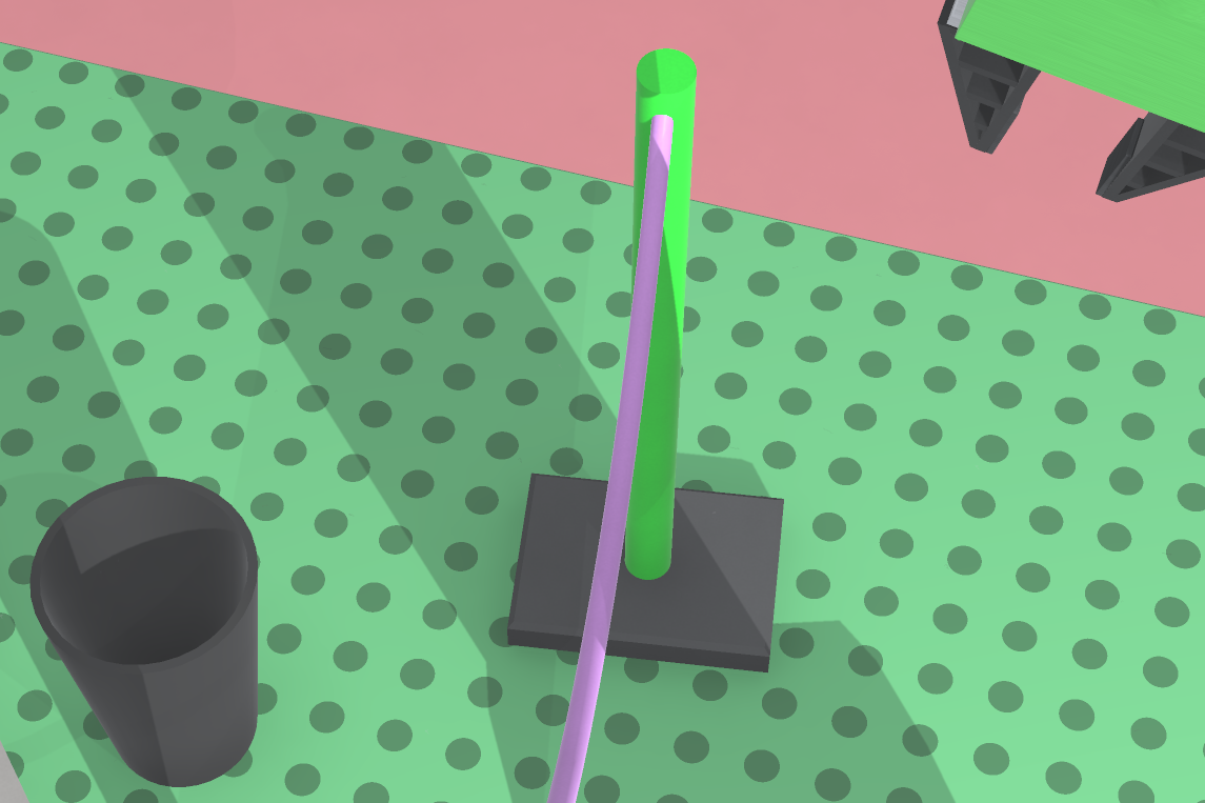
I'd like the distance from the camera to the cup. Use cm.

84.8 centimeters

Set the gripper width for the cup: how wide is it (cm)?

6.3 centimeters

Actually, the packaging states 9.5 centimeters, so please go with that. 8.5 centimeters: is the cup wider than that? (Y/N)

Y

